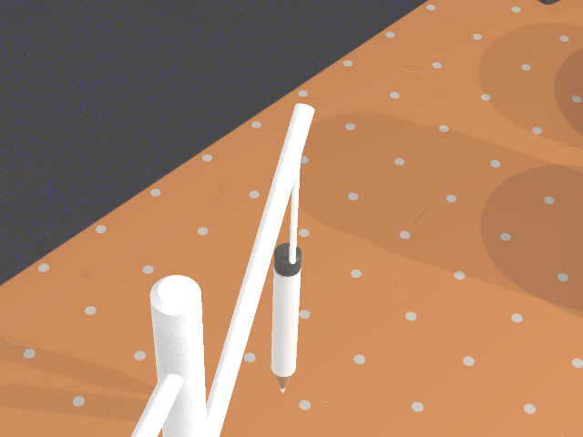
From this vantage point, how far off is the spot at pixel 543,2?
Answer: 0.766 metres
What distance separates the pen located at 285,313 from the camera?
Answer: 0.497 metres
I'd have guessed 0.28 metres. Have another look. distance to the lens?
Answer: 0.497 metres
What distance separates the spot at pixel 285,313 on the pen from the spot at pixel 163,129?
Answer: 1.205 metres
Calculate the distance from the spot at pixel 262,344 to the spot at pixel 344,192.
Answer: 0.105 metres
